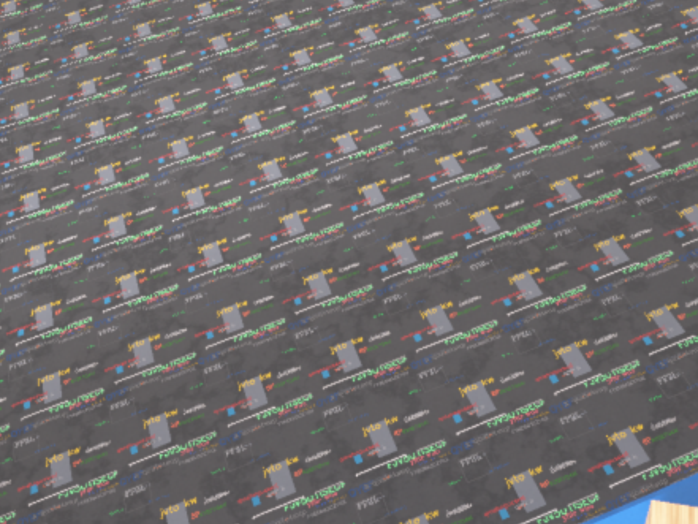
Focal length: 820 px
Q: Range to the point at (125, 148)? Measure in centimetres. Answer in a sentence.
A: The z-distance from the camera to the point at (125, 148) is 169 centimetres.
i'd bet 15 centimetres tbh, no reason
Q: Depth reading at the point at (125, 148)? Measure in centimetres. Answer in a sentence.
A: The range from the camera to the point at (125, 148) is 169 centimetres.
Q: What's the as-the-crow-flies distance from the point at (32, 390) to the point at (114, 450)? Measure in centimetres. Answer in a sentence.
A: Between the point at (32, 390) and the point at (114, 450), the distance is 20 centimetres.
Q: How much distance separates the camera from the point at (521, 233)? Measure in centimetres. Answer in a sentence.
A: The camera is separated from the point at (521, 233) by 137 centimetres.
